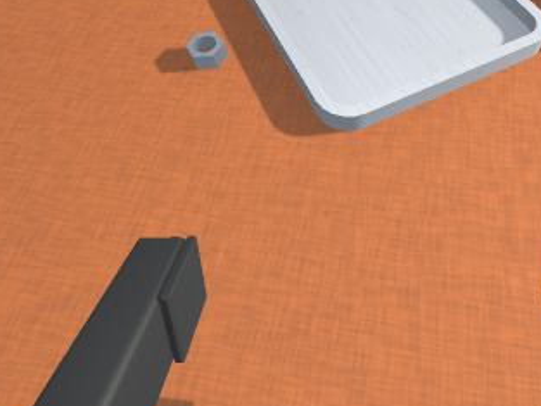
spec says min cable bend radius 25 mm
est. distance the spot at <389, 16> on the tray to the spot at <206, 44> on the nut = 93 mm
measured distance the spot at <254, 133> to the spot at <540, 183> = 120 mm
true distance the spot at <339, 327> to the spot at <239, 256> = 44 mm
